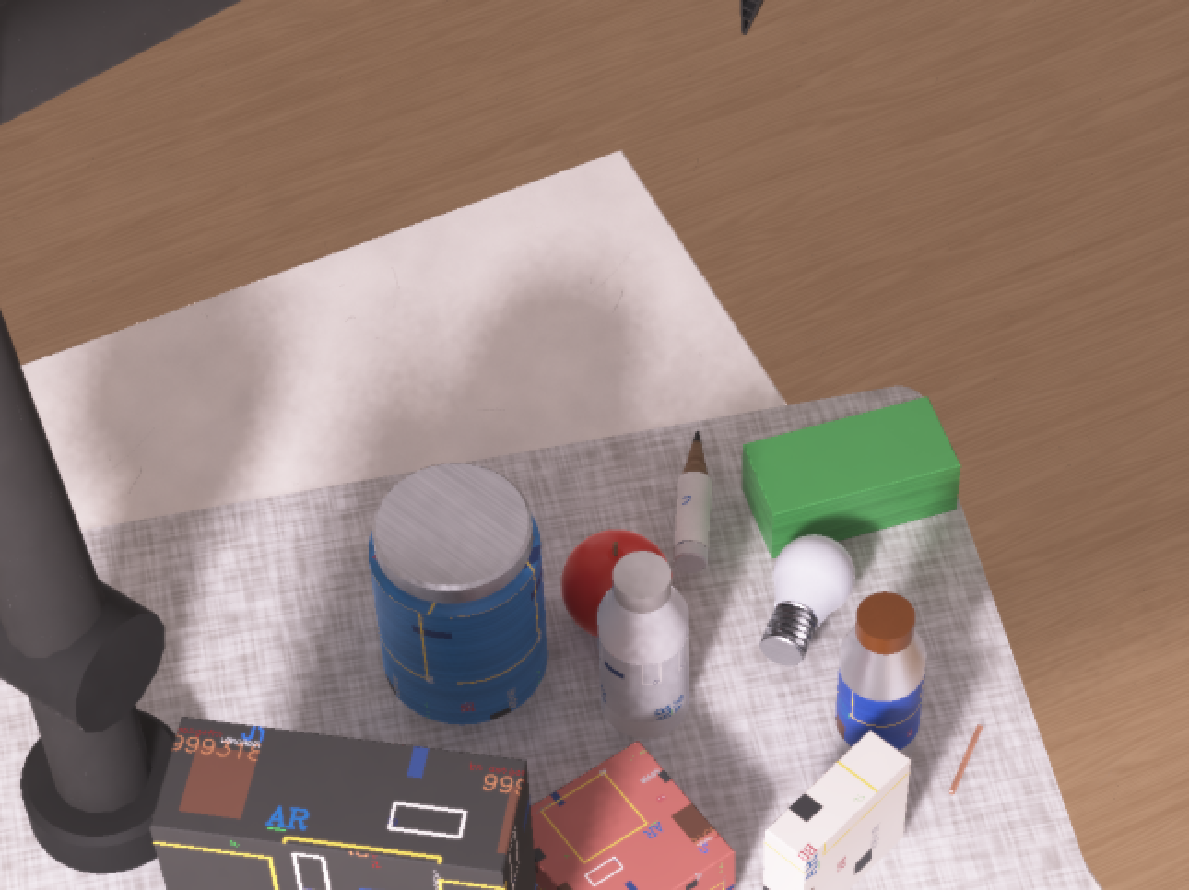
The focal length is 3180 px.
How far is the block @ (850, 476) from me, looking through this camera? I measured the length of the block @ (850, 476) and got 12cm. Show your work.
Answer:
Physical size: about 12.0 cm (given)
Endpoints: (750, 503), (951, 450)
Apparent size = sqrt((951 - 750)^2 + (503 - 450)^2) = 208 px
Distance from the camera = focal length * physical size / apparent size = 3180 * 12.0 / 208 = 183.5 cm
